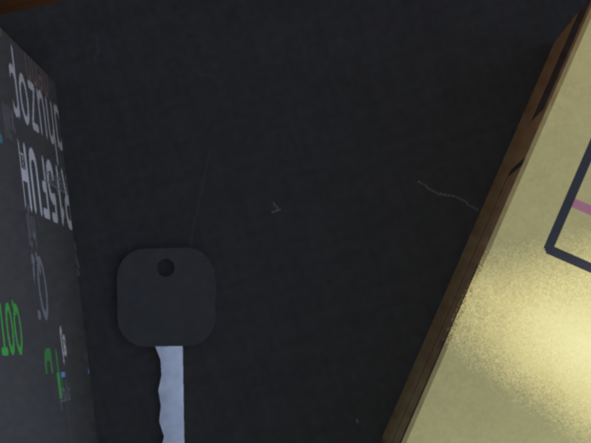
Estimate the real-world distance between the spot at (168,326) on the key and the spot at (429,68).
Approx. 8.3 centimeters.
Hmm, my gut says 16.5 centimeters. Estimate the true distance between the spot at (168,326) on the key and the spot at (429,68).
Approx. 8.3 centimeters.
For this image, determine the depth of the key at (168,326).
Approx. 38.7 centimeters.
